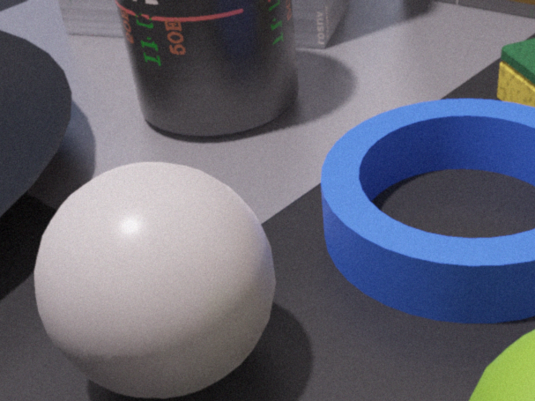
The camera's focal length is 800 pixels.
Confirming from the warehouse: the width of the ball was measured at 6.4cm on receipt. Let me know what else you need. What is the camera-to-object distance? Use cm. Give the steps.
Physical size = 6.4 cm (your figure)
Edges: (37, 259), (271, 301)
Apparent size = sqrt((271 - 37)^2 + (301 - 259)^2) = 238 px
Depth = focal length * physical size / apparent size = 800 * 6.4 / 238 = 21.5 cm
